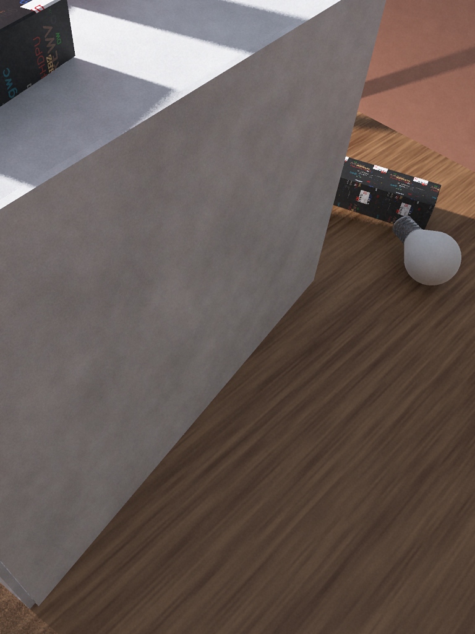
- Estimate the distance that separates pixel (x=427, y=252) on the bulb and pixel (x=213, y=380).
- ~27 centimeters
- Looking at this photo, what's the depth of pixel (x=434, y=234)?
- ~57.7 centimeters
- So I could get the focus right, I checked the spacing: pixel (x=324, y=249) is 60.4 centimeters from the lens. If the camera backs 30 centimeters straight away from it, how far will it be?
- 90.4 centimeters
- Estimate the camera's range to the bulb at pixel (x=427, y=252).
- ~54.1 centimeters
